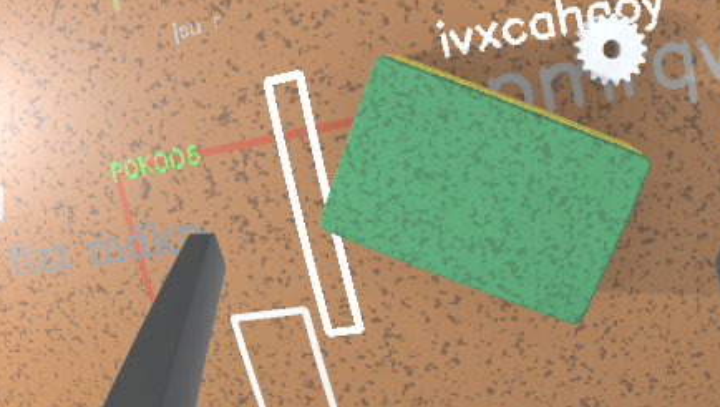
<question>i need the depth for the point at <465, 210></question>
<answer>21.9 centimeters.</answer>
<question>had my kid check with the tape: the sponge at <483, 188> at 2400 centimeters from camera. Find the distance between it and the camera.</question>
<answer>That 2400 centimeters doesn't fit this picture. I'd estimate 21.6 centimeters.</answer>
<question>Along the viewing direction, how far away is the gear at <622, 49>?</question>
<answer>Roughly 21.6 centimeters.</answer>
